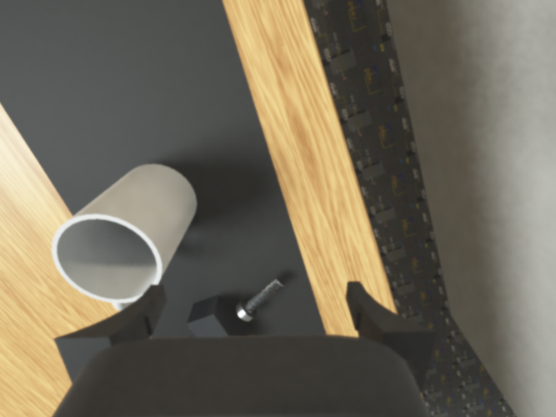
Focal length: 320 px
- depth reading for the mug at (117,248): 10.6 in
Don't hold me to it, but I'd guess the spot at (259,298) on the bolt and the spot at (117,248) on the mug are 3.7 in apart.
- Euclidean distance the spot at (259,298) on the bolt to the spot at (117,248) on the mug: 5.8 in
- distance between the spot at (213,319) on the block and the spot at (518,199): 24.9 in
